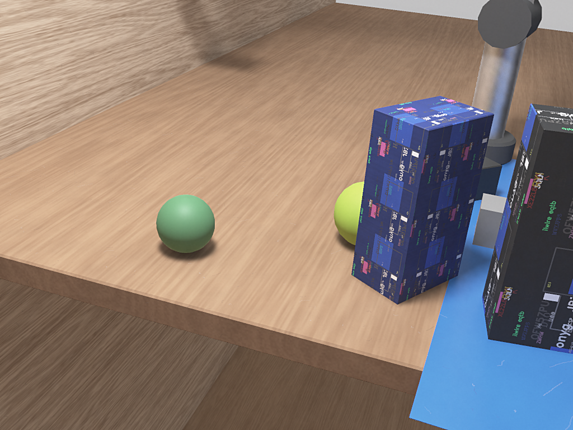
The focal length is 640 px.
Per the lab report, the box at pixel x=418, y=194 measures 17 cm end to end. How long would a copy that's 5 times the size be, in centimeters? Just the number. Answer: 85
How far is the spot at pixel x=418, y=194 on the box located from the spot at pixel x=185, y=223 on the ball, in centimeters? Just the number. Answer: 19.5
